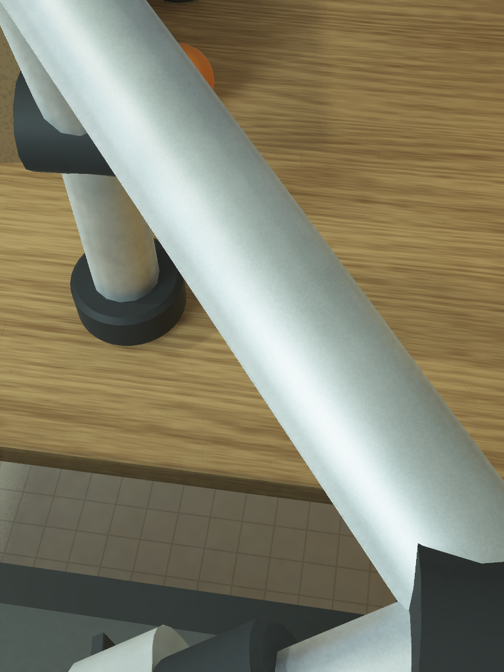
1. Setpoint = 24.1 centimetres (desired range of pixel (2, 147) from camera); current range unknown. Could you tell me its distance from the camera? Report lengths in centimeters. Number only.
71.7
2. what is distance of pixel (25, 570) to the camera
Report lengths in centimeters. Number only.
43.7
